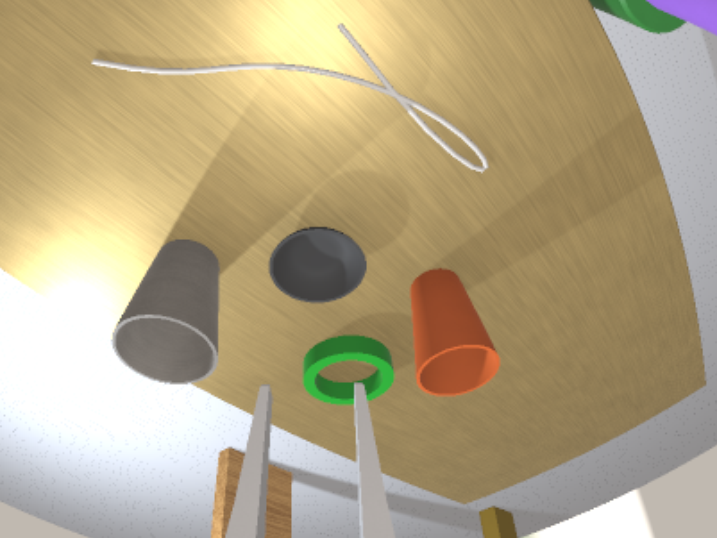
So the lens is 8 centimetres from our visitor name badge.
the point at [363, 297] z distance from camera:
45 centimetres
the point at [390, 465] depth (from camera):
72 centimetres
